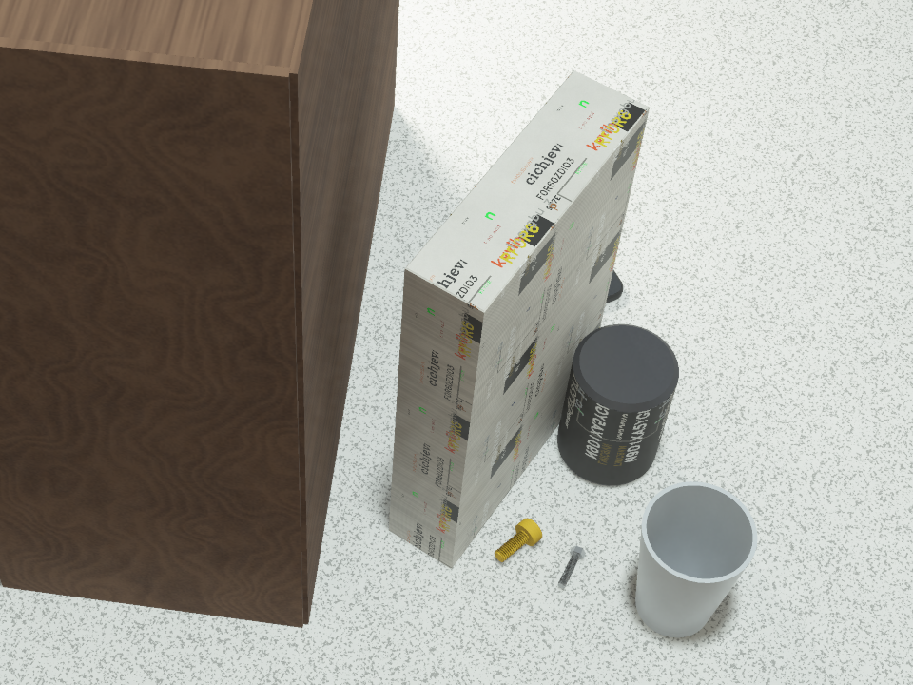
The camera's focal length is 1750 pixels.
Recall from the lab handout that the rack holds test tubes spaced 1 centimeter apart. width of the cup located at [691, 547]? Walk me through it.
Depth ≈ 115.5 cm
Opposite edges: (640, 555), (748, 564)
Size in pixels = √((748 - 640)² + (564 - 555)²) = 108 px
True size = depth × size in pixels / focal length = 115.5 × 108 / 1750 = 7.1 cm
